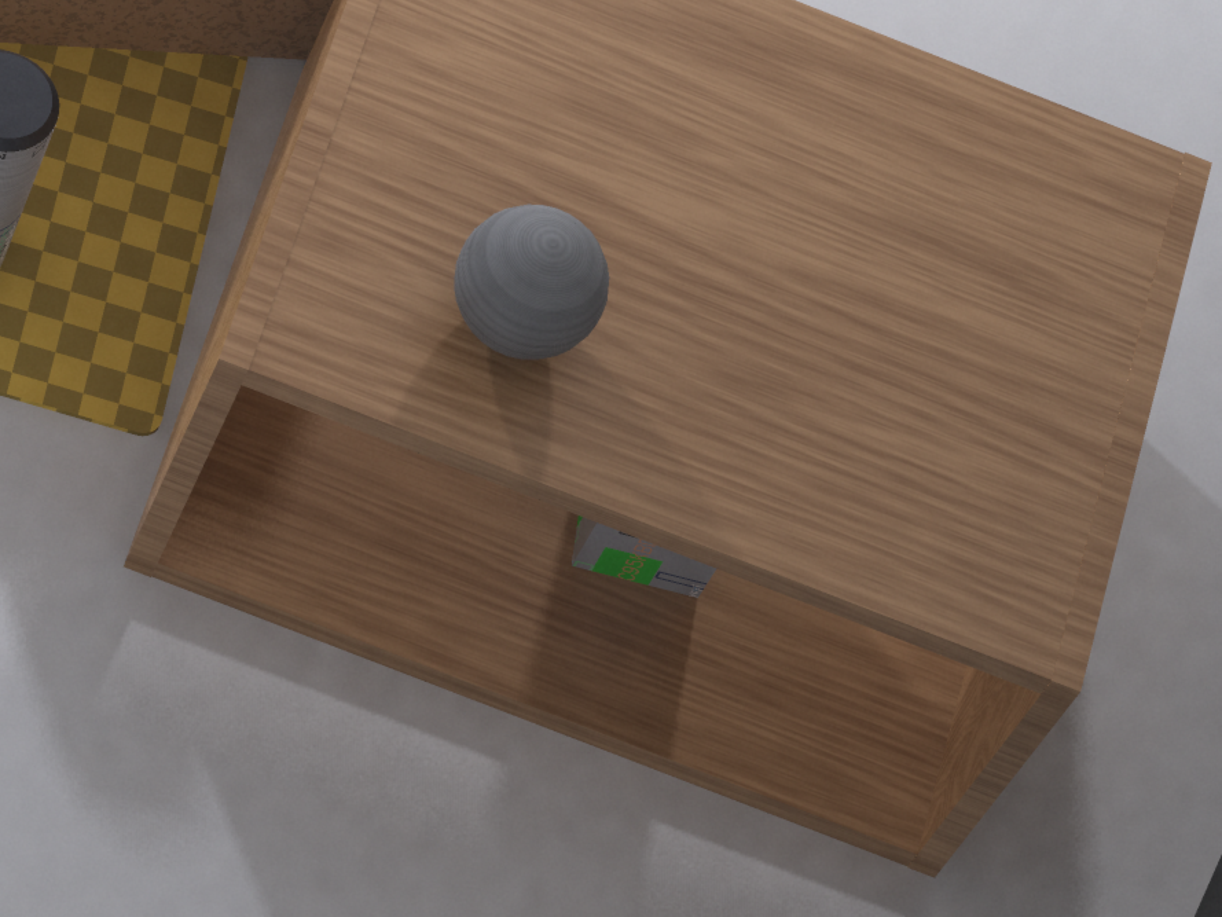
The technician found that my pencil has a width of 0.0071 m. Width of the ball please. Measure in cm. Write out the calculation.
Distance from the camera ≈ 252.3 cm
Edge pixels: (454, 282), (608, 282)
Span in pixels = 608 − 454 = 154 px
Focal length ≈ 5910 px
Physical span = distance from the camera × span in pixels ÷ focal length = 252.3 × 154 ÷ 5910 = 6.6 cm
